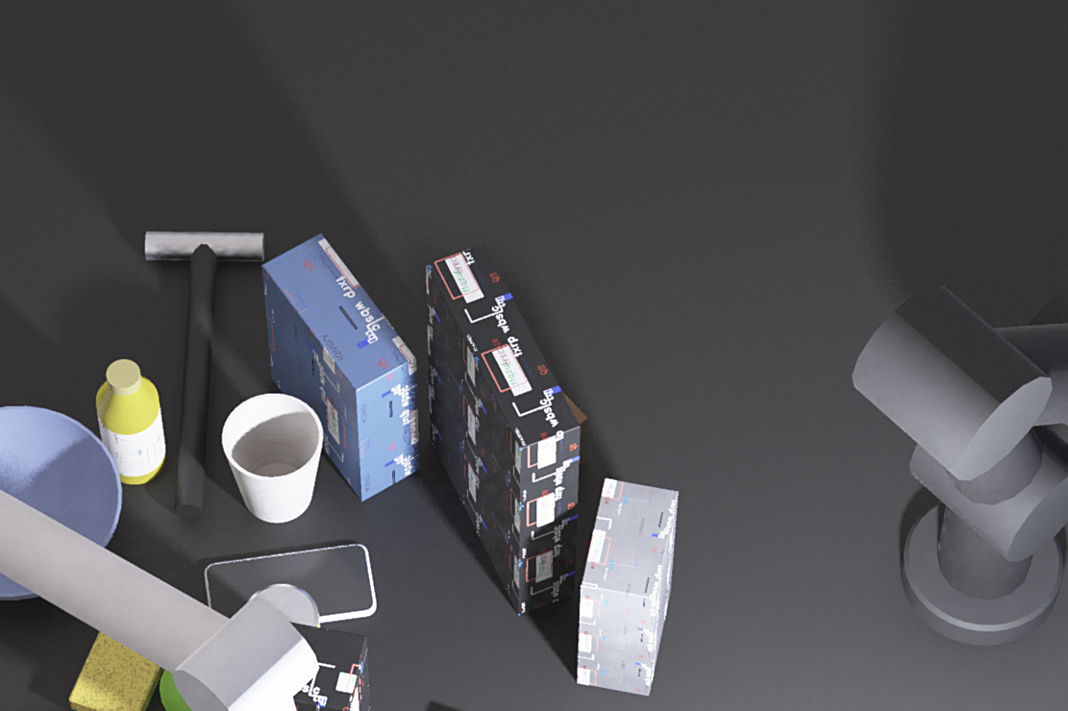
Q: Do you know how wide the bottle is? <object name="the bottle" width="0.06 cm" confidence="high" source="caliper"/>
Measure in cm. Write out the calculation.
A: 0.06 cm can't be right, so I'll go by the picture.
Depth ≈ 367.9 cm
Endpoints: (99, 426), (161, 417)
Size in the image = √((161 - 99)² + (426 - 417)²) = 63 px
Focal length ≈ 4120 px
Physical size = depth · size in the image / focal length = 367.9 · 63 / 4120 = 5.6 cm
